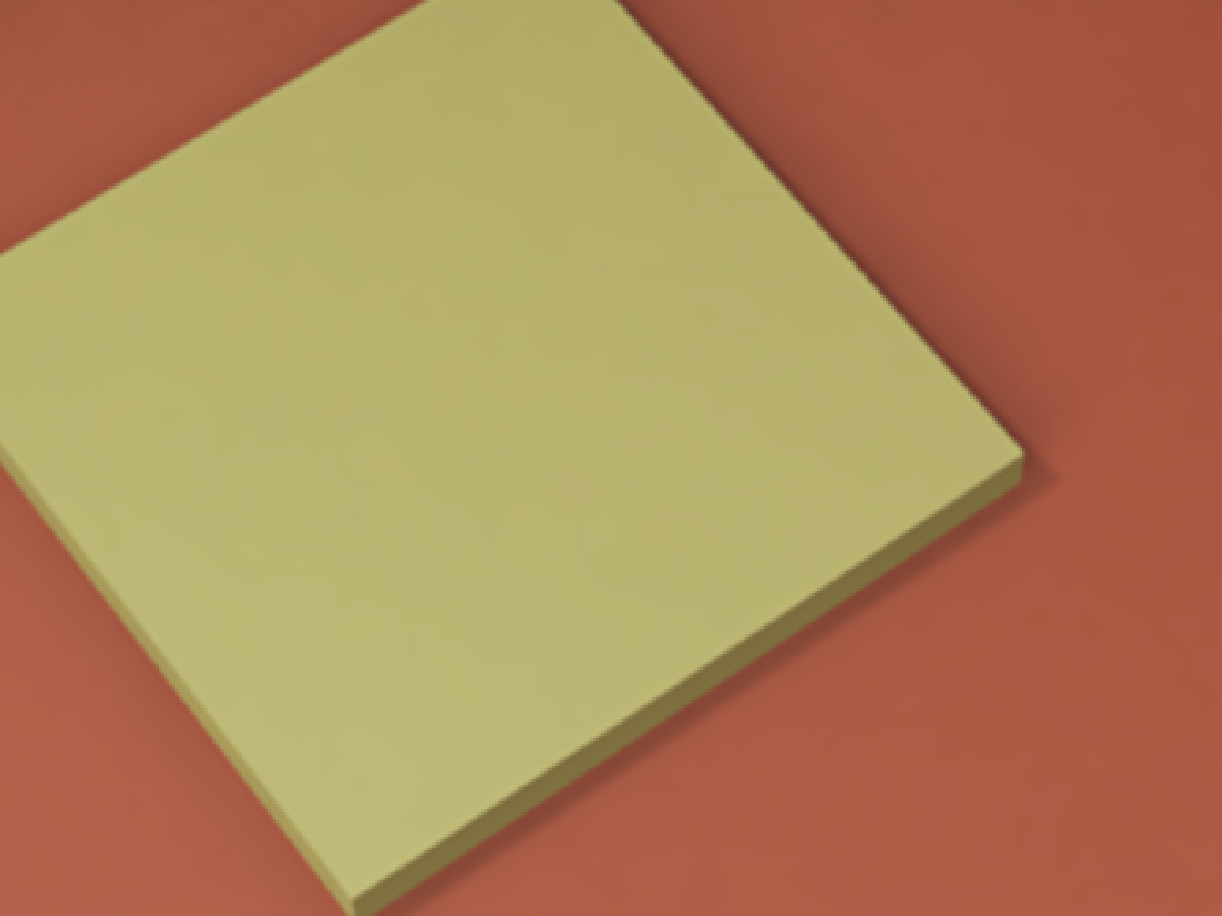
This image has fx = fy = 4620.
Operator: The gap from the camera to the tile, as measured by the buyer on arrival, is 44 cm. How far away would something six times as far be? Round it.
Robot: 264 cm.
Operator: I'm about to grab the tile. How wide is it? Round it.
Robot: Approx. 8 cm.
